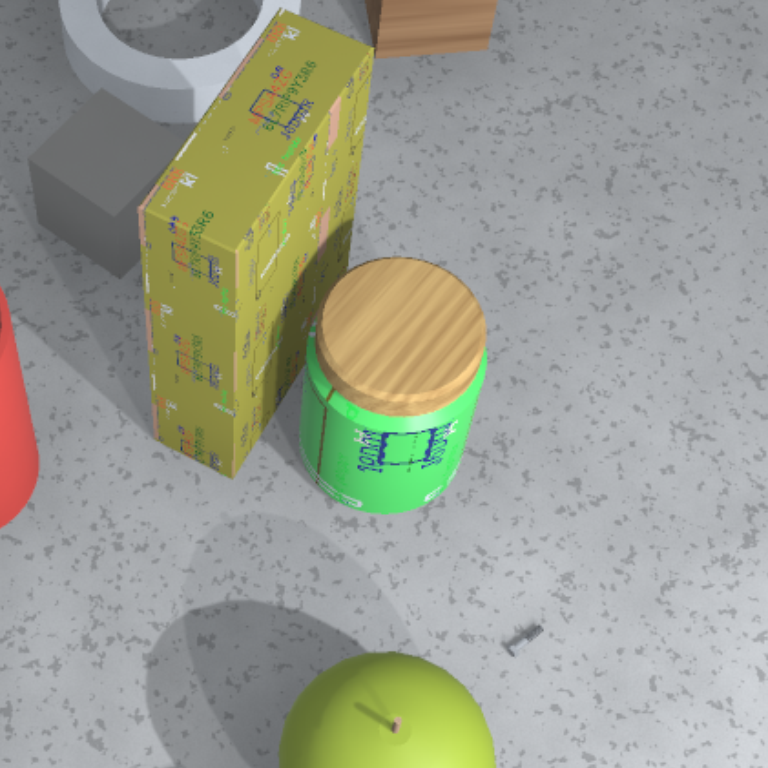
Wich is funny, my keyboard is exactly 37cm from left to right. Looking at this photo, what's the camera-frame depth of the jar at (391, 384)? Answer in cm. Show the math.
Physical size ≈ 6.3 cm
Opposite edges: (305, 368), (477, 402)
Size in the image = √((477 − 305)² + (402 − 368)²) = 175 px
Focal length ≈ 1710 px
Distance = focal length × physical size ÷ size in the image = 1710 × 6.3 ÷ 175 = 61.6 cm
